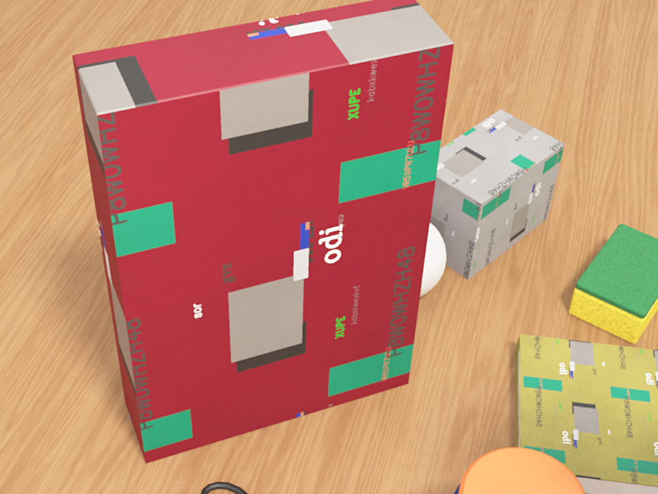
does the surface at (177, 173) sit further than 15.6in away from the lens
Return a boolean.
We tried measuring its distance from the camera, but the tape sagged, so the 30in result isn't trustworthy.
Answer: true
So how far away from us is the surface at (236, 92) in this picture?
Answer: about 20.9in
